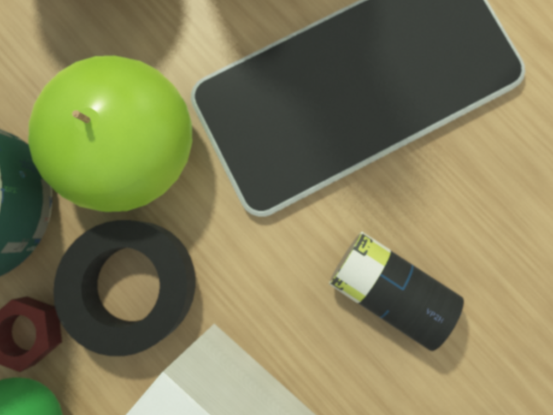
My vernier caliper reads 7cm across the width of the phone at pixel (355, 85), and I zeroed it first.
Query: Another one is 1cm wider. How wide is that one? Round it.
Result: 8cm
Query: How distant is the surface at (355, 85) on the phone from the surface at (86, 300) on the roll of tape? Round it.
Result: 15cm
